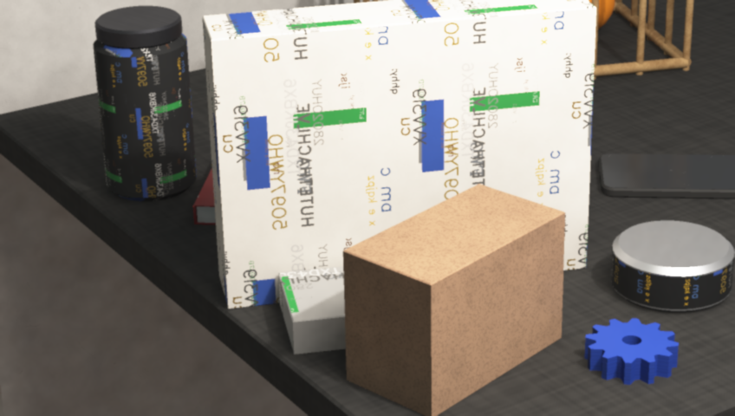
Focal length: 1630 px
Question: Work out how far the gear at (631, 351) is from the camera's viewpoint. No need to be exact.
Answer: 105 cm.

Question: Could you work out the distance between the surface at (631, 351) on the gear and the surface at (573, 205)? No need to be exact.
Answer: 15 cm.

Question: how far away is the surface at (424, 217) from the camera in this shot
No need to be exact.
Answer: 105 cm.

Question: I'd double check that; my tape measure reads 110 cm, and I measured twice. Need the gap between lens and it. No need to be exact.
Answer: 110 cm.

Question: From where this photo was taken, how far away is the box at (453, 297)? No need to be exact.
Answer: 103 cm.

